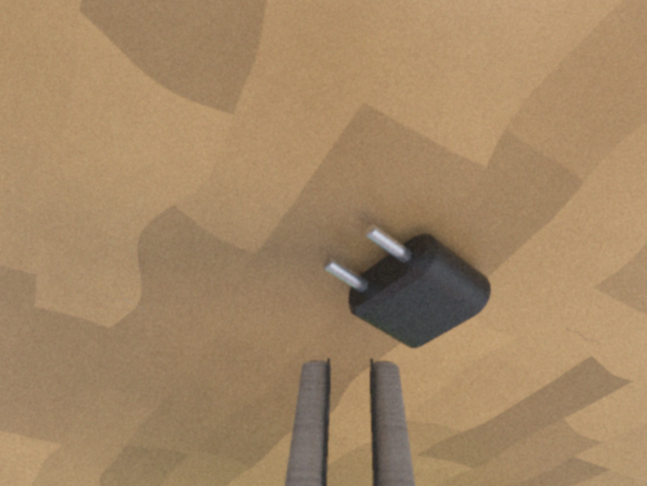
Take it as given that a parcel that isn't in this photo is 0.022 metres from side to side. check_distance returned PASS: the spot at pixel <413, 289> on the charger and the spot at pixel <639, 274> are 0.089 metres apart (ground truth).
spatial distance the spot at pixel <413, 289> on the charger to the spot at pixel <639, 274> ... 0.089 metres
